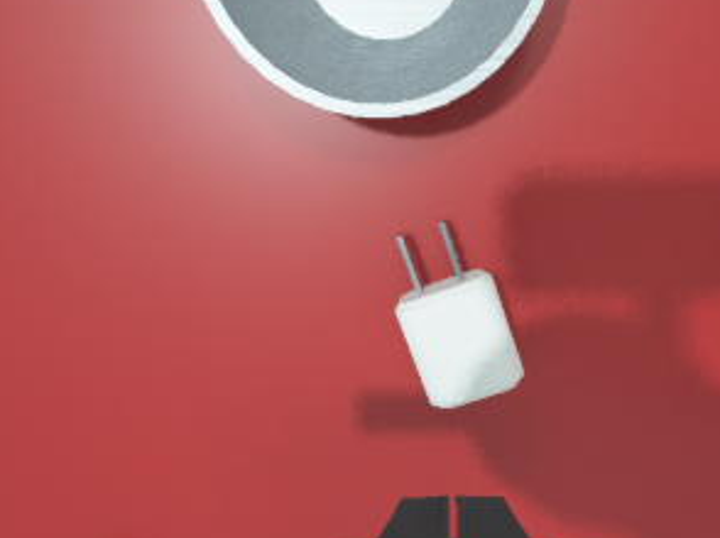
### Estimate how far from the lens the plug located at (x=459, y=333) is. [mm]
179

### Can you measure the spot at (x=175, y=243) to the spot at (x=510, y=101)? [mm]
109

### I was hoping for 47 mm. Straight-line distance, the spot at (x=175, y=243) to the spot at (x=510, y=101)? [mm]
109

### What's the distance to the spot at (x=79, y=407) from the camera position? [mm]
222

